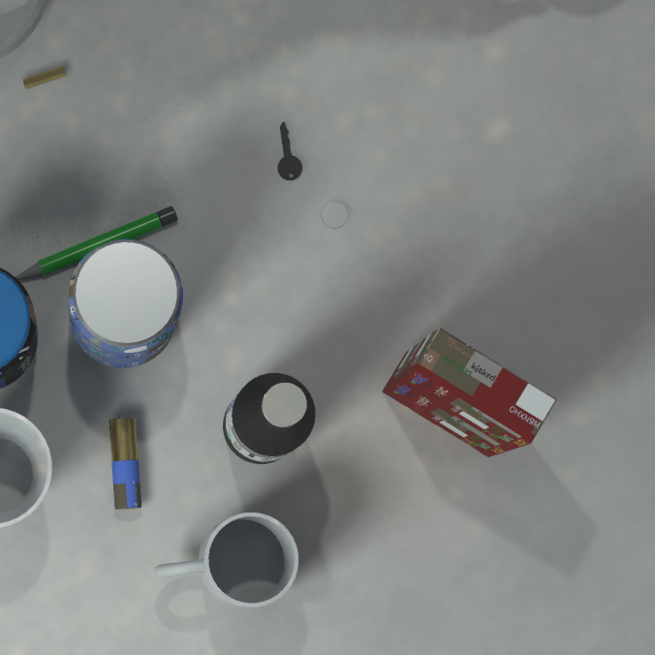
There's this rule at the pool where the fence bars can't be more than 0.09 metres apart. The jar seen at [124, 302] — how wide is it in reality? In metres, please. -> 0.08
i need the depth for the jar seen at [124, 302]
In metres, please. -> 1.76
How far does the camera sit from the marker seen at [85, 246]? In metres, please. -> 1.91
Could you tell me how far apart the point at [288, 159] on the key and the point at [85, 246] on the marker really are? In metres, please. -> 0.18
